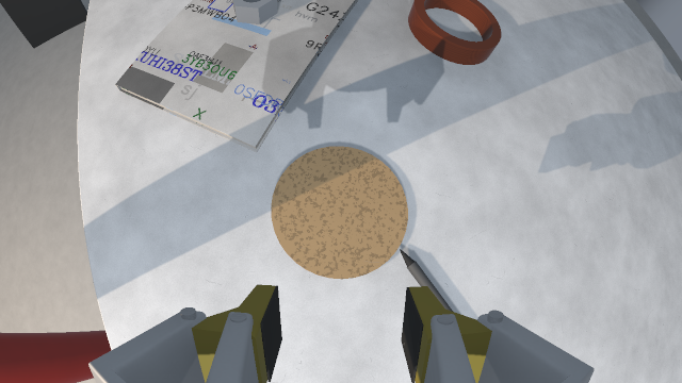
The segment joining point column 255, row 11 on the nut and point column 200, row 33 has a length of 5cm.
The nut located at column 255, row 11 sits 26cm from the camera.
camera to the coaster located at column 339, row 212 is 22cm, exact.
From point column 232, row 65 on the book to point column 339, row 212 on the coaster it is 14cm.
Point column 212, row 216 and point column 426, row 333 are 17cm apart.
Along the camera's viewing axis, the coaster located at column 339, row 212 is 22cm out.
